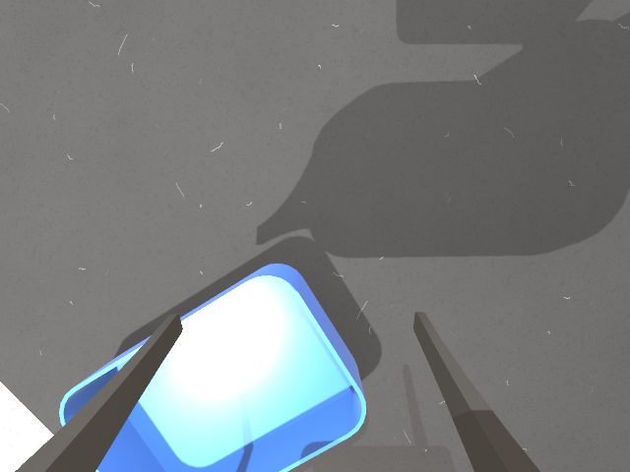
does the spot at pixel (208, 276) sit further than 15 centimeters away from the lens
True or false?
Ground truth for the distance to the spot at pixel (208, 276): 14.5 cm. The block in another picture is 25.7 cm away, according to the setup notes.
false

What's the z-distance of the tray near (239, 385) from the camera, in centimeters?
14.7

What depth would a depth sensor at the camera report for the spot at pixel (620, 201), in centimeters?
13.7

